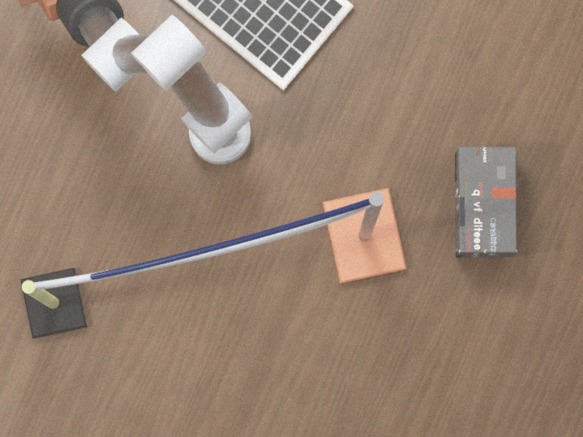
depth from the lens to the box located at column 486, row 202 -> 9.7 ft
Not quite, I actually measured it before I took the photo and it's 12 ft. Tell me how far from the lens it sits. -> 12 ft
